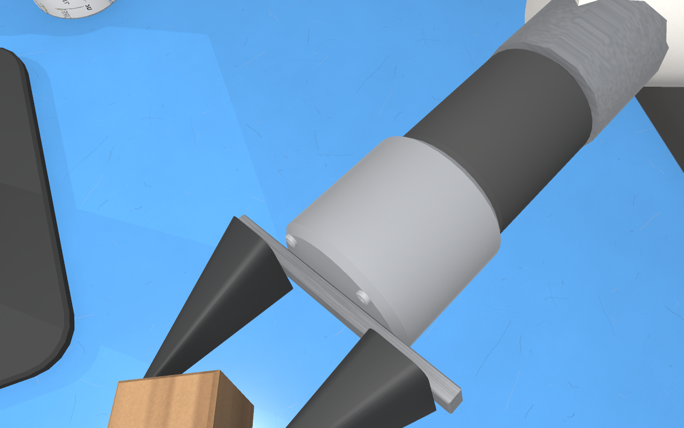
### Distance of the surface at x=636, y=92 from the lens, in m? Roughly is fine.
0.23

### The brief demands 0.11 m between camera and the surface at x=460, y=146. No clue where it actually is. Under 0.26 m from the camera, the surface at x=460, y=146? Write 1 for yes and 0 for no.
1

